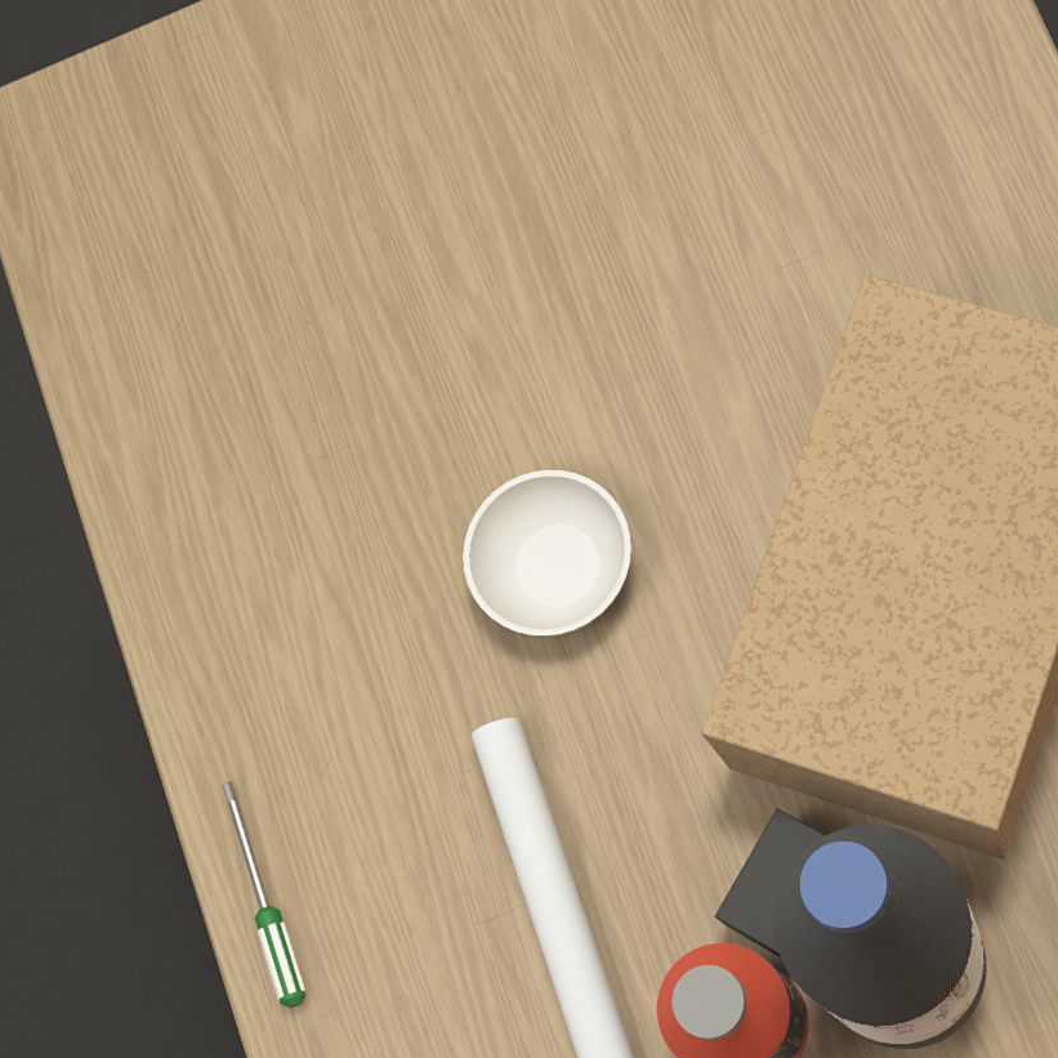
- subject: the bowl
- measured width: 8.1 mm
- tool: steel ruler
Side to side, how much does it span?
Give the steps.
8.1 mm can't be right, so I'll go by the picture.
Depth: about 119.1 cm
Endpoints: (464, 552), (629, 552)
Apparent size = 629 - 464 = 165 px
Focal length: about 2450 px
Physical size = depth * apparent size / focal length = 119.1 * 165 / 2450 = 8.0 cm
